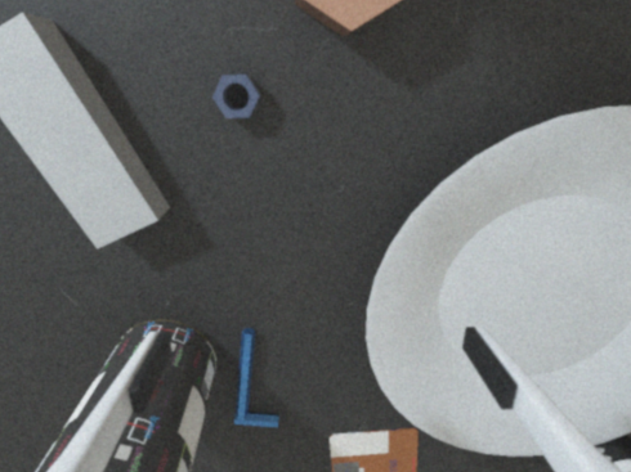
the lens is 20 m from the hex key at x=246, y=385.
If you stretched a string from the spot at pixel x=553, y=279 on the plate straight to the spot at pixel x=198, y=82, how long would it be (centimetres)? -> 19 cm
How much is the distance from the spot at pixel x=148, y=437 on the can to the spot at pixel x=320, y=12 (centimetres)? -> 16 cm
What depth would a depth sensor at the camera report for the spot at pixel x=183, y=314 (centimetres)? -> 19 cm
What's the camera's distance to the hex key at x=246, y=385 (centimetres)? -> That 20 m doesn't fit this picture. I'd estimate 20 cm.
